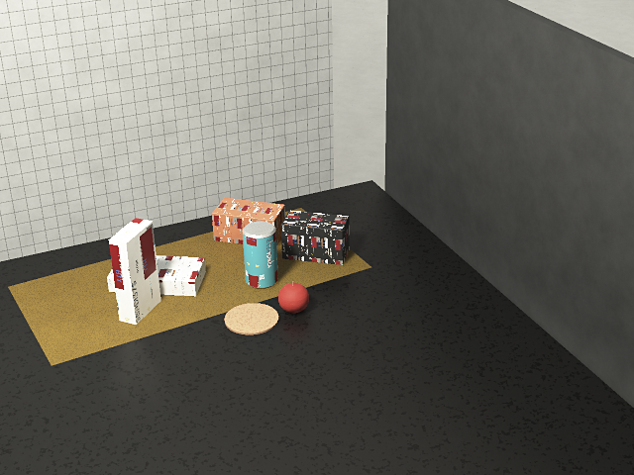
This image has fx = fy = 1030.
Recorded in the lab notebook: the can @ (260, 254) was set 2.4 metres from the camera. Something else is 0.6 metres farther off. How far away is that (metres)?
3 metres
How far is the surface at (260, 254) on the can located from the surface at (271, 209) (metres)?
Approx. 0.26 metres
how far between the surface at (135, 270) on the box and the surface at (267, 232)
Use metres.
Approx. 0.32 metres
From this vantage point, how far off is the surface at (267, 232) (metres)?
Approx. 2.39 metres
